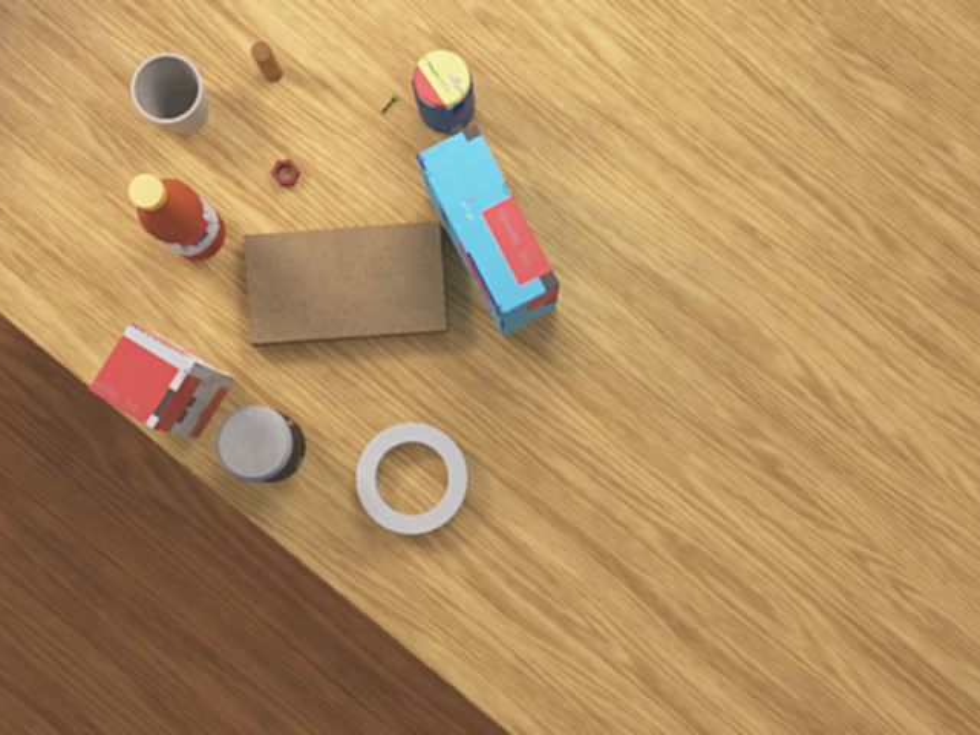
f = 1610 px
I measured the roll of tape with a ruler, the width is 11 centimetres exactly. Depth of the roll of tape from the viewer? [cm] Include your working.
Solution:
Physical span = 11.0 cm, as given
Endpoints: (373, 517), (450, 440)
Span in the image = sqrt((450 - 373)^2 + (517 - 440)^2) = 109 px
Depth = focal length * physical span / span in the image = 1610 * 11.0 / 109 = 162.5 cm
